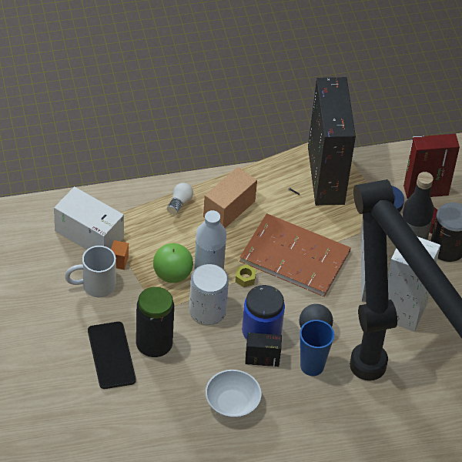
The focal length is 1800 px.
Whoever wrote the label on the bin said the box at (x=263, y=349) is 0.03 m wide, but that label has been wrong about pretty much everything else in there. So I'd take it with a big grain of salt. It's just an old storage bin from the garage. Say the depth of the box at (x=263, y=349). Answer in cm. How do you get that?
Real span ≈ 6.5 cm
Edges: (246, 348), (280, 351)
Span in the image = √((280 - 246)² + (351 - 348)²) = 34 px
Depth = focal length · real span / span in the image = 1800 · 6.5 / 34 = 344.1 cm
